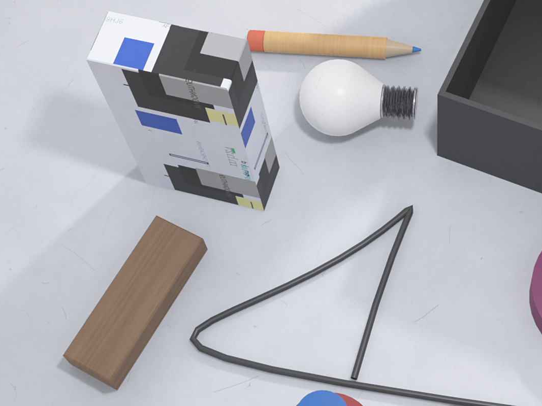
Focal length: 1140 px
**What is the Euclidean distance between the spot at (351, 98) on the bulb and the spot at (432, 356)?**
~196 mm

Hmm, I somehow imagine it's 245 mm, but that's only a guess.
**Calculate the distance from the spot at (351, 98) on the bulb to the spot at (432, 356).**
~196 mm

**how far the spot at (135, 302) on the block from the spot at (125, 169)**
It comes to 125 mm.

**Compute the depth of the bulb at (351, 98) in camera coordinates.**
That's 839 mm.

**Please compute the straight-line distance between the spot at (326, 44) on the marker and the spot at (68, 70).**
I'd say 215 mm.

